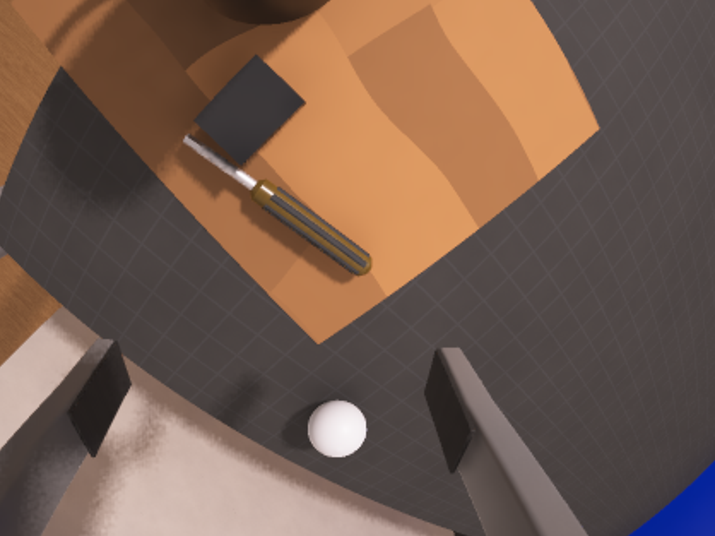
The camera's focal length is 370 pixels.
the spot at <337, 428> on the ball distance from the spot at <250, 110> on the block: 187 mm
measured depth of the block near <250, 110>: 146 mm
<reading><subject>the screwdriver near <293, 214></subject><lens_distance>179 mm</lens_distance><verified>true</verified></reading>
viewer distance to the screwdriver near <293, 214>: 179 mm
